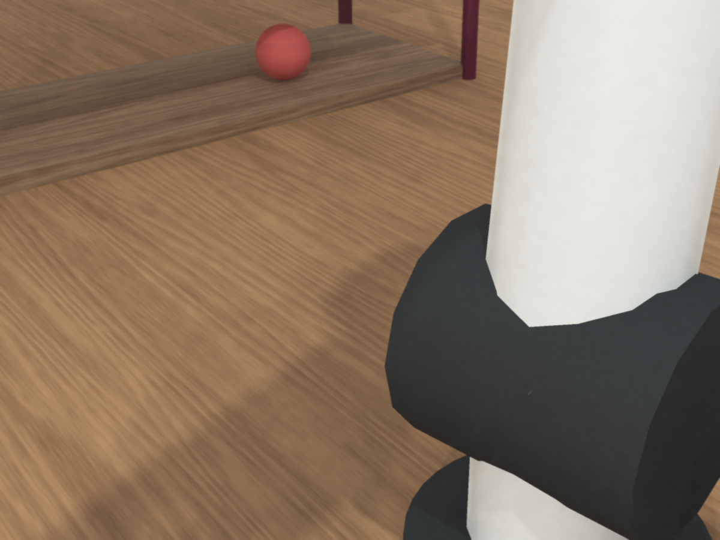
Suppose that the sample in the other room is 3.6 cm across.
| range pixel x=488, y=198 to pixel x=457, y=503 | 41.8 cm |
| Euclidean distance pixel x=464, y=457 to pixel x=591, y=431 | 14.9 cm |
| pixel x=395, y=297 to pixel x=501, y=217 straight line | 33.1 cm |
